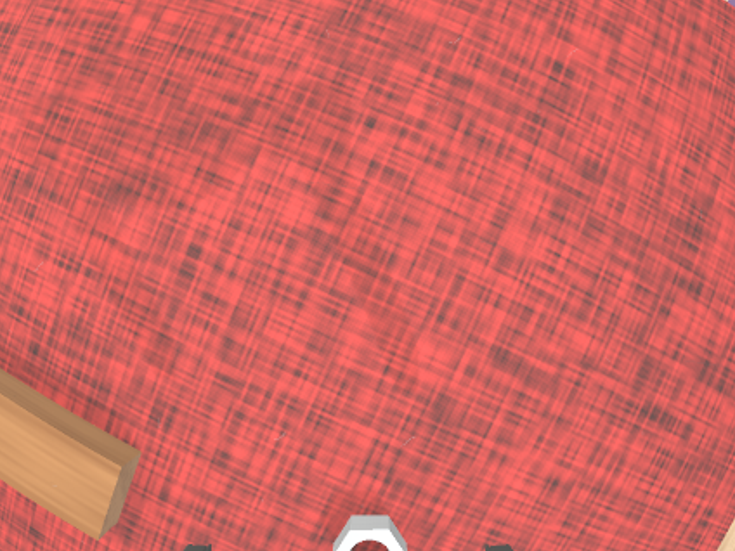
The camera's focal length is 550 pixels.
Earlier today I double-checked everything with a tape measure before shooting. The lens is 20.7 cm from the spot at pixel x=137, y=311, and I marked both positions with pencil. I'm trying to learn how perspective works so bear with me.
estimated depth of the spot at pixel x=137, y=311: 20.7 cm.
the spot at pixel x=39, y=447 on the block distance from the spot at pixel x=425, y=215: 18 cm.
